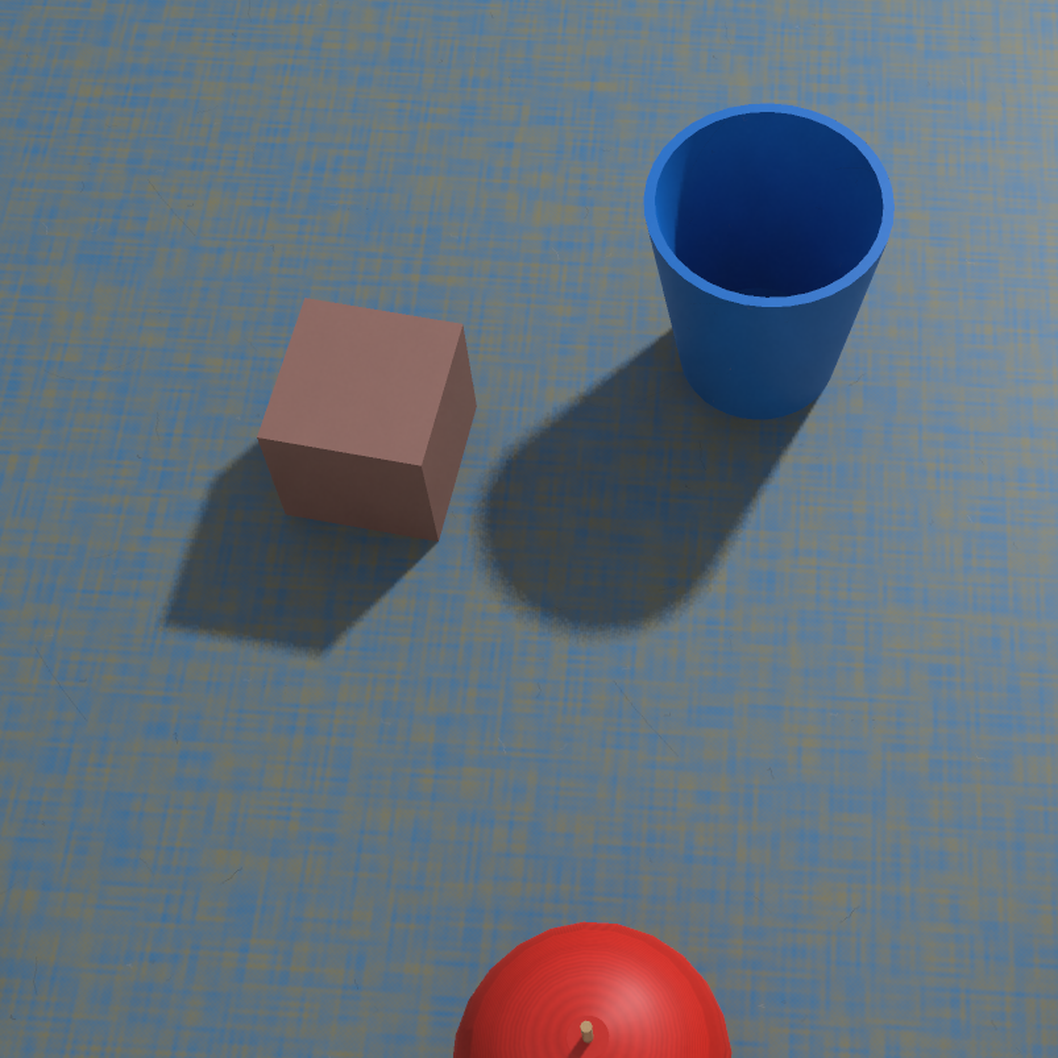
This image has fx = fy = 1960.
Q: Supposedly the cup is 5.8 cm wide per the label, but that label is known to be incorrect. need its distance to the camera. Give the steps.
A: True span ≈ 6.3 cm
Endpoints: (645, 210), (861, 300)
Span in pixels = √((861 − 645)² + (300 − 210)²) = 234 px
Distance = focal length × true span ÷ span in pixels = 1960 × 6.3 ÷ 234 = 52.8 cm
